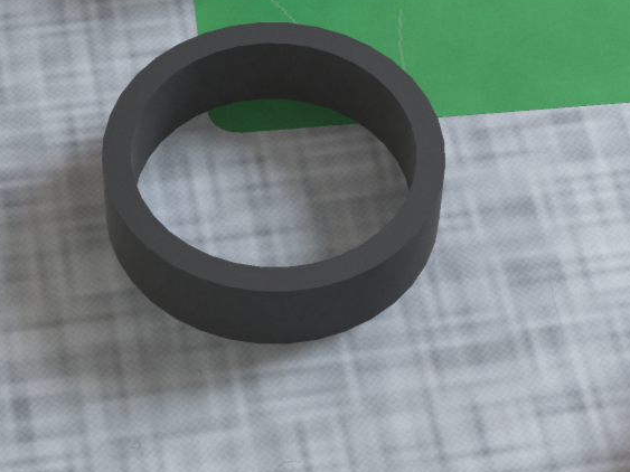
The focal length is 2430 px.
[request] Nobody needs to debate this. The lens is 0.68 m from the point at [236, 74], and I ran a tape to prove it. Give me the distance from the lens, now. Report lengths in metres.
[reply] 0.68 m
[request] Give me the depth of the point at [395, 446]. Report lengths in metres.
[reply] roughly 0.62 m
